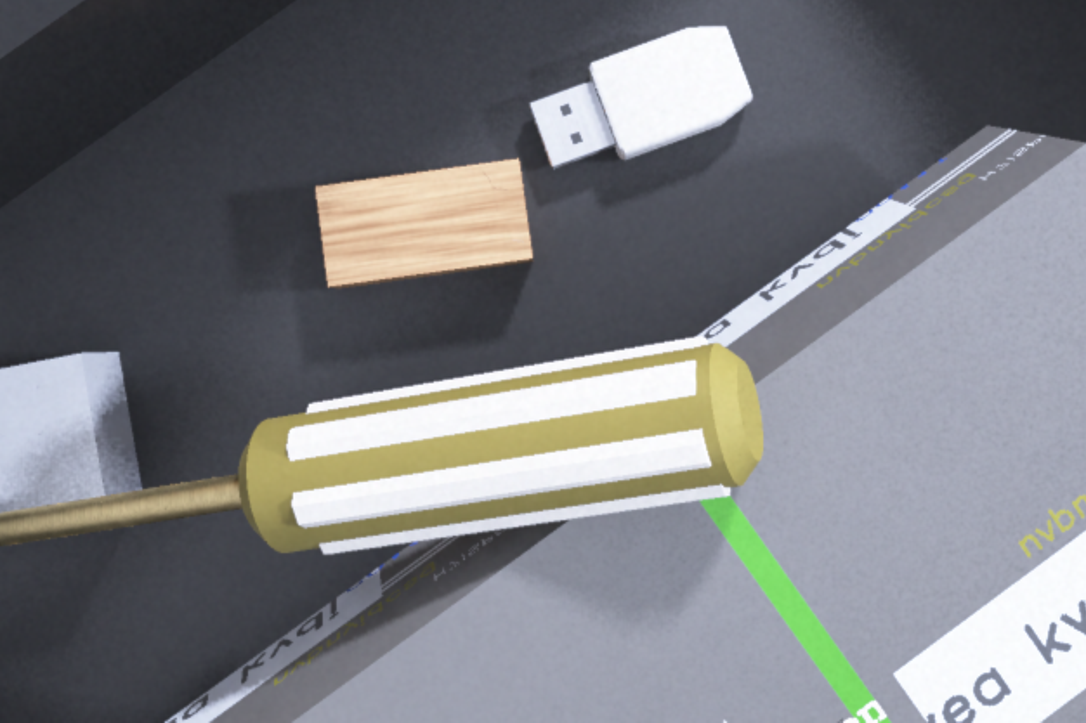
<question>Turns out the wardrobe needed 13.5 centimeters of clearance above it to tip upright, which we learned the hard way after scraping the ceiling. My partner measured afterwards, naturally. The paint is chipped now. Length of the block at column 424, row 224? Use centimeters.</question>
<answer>3.4 centimeters</answer>
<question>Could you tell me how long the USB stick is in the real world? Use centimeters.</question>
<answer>3.7 centimeters</answer>
